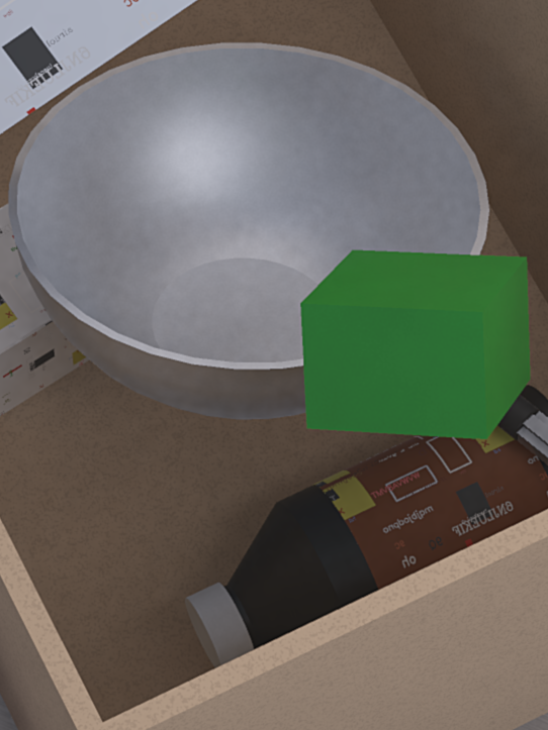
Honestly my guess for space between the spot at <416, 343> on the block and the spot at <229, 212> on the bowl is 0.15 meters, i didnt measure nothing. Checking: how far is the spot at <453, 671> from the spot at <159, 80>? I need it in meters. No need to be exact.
0.25
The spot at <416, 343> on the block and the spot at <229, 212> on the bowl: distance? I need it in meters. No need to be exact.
0.21
